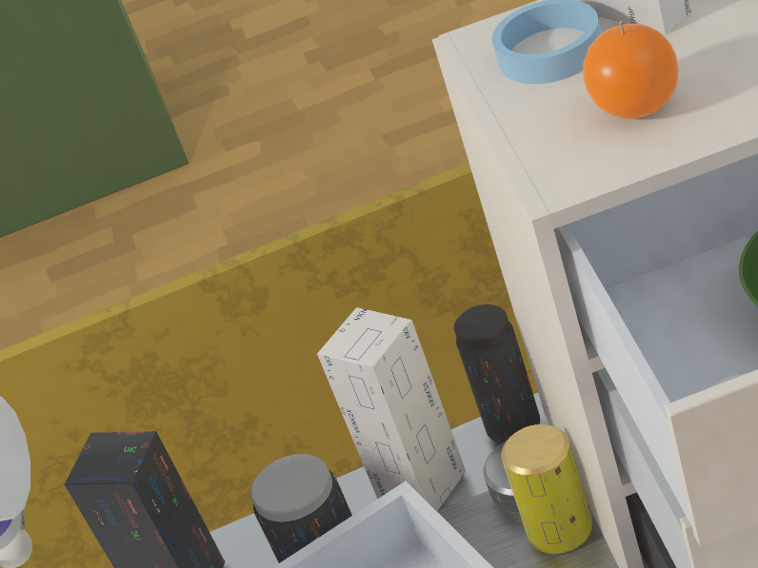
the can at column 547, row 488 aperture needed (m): 0.06
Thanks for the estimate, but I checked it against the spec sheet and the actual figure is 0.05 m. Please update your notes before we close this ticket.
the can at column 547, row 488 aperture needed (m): 0.05
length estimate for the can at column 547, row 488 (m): 0.1
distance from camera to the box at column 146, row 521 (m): 1.24
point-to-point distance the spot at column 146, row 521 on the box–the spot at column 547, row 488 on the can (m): 0.3
